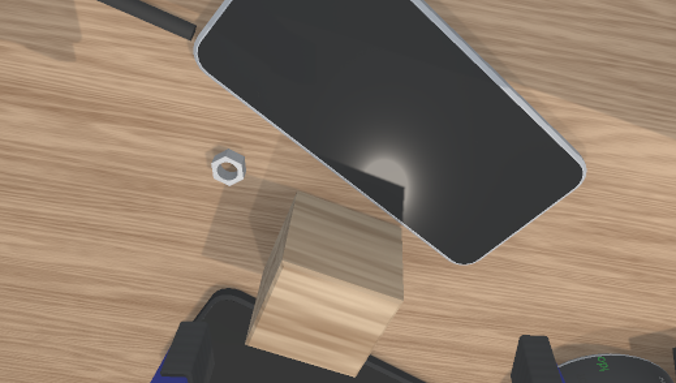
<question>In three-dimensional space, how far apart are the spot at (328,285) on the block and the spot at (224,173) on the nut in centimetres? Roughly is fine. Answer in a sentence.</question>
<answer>Going straight from the spot at (328,285) on the block to the spot at (224,173) on the nut covers 7 cm.</answer>
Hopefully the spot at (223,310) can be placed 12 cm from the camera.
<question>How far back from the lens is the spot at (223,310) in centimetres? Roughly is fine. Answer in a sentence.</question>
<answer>In camera coordinates, the spot at (223,310) has a depth of 31 cm.</answer>
